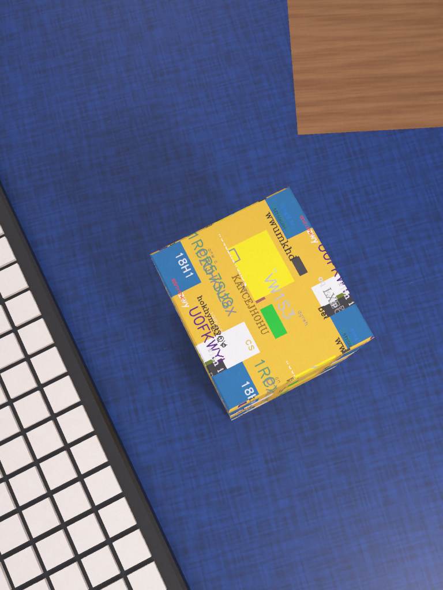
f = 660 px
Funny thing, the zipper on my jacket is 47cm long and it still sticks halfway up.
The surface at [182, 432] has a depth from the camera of 39cm.
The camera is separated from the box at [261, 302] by 28cm.
